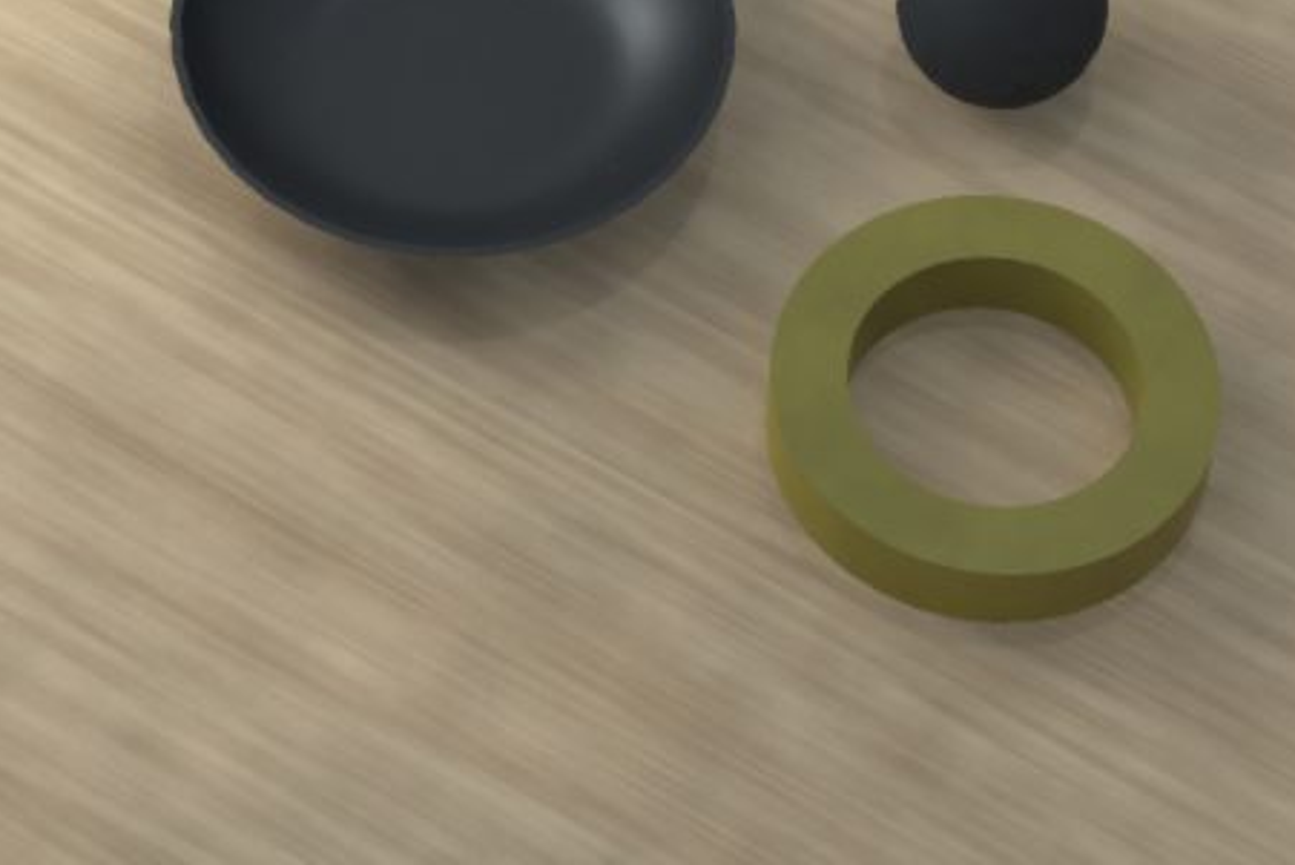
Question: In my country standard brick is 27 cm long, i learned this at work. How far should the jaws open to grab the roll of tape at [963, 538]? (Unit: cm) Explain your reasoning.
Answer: Depth ≈ 132.9 cm
Edges: (767, 384), (1215, 434)
Apparent span = √((1215 − 767)² + (434 − 384)²) = 451 px
Focal length ≈ 5190 px
True span = depth × apparent span ÷ focal length = 132.9 × 451 ÷ 5190 = 11.5 cm
